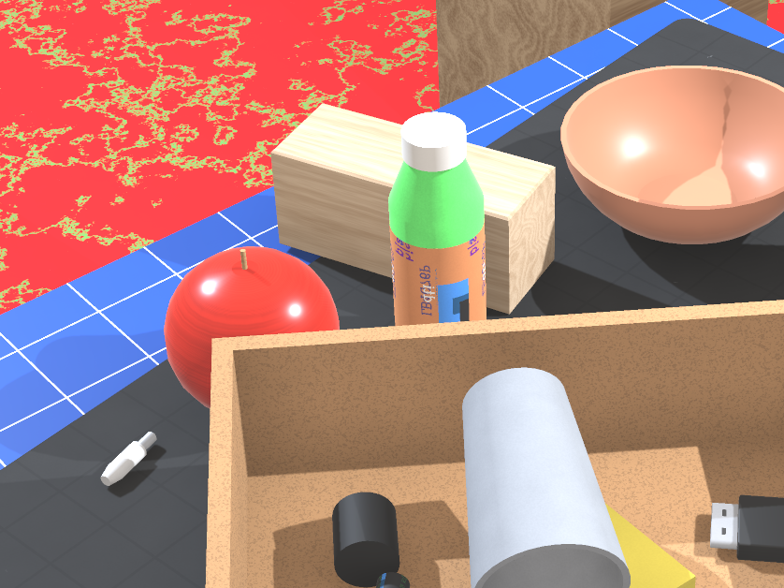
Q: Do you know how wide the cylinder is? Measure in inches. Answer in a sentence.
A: It's about 1.1 inches across.
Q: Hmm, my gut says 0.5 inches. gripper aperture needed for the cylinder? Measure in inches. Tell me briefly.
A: Somewhere near 1.1 inches.
